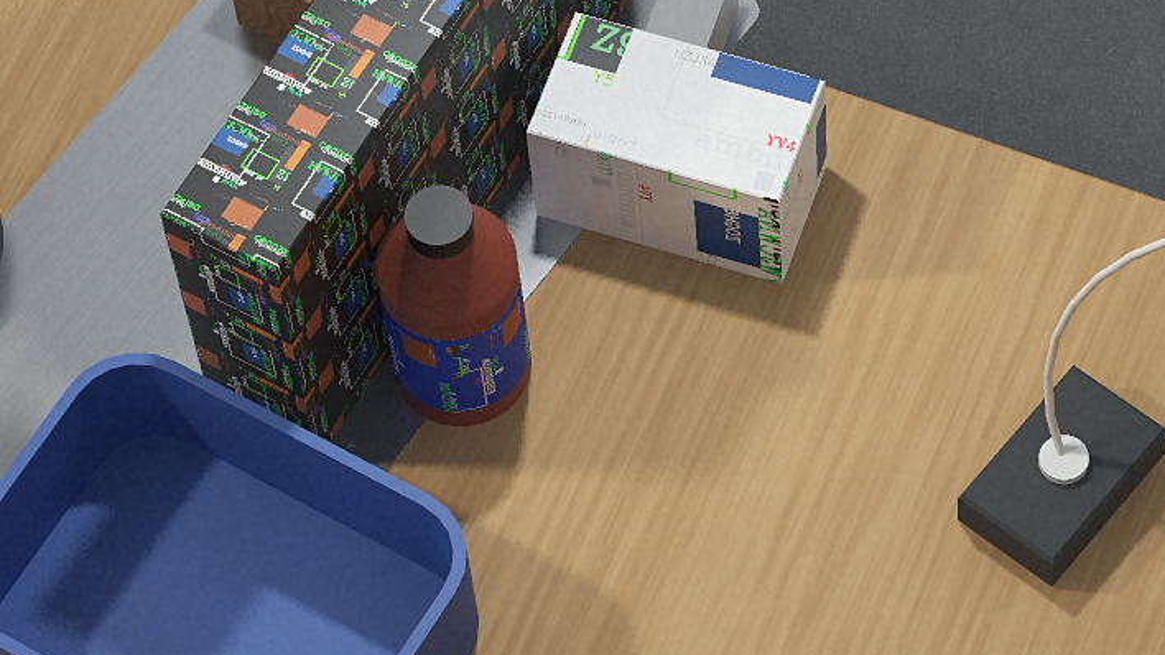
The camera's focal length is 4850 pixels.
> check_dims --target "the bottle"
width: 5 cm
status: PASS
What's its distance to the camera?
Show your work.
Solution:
Real size: about 5.0 cm (as stated)
Opposite edges: (384, 316), (522, 295)
Apparent size = sqrt((522 - 384)^2 + (316 - 295)^2) = 140 px
Distance from the camera = focal length * real size / apparent size = 4850 * 5.0 / 140 = 173.2 cm
